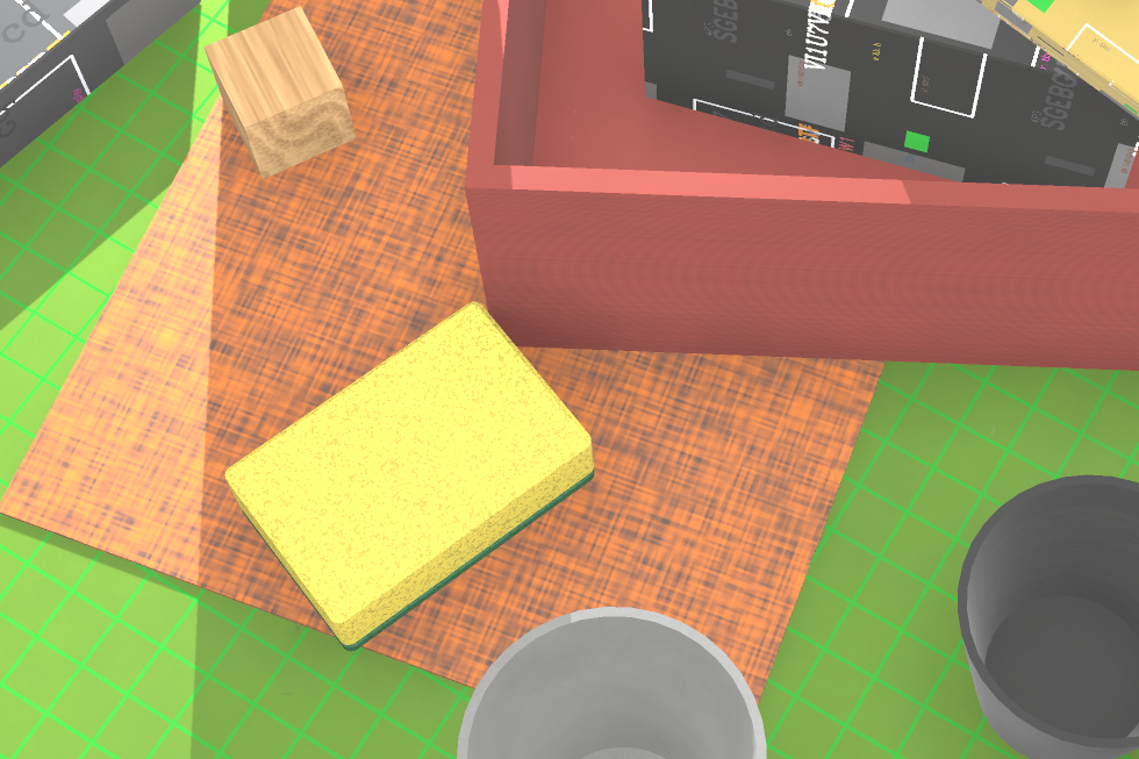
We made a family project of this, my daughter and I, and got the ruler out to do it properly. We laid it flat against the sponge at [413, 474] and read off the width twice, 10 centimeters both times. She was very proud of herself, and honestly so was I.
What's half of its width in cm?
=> 5 centimeters.
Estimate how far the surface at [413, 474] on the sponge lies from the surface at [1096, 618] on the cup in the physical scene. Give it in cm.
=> Approximately 31.7 centimeters.
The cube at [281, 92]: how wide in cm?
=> Approximately 5.4 centimeters.
